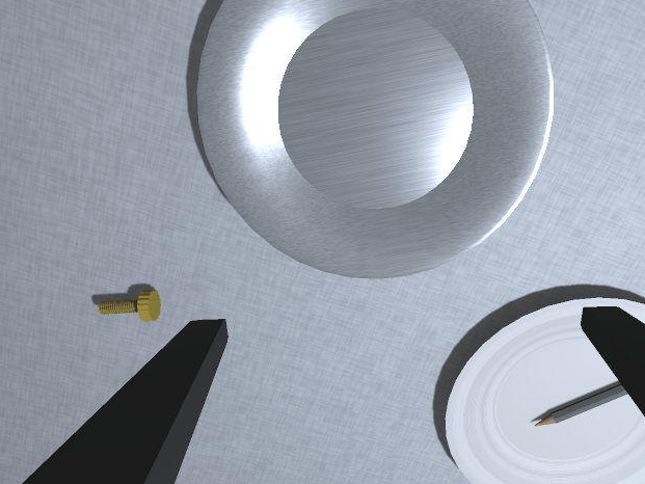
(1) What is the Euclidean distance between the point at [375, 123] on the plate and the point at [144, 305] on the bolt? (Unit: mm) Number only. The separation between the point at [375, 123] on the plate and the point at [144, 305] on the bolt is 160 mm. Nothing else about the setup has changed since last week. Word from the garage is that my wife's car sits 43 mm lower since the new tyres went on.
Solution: 160
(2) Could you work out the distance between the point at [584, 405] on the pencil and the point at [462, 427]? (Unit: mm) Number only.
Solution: 77
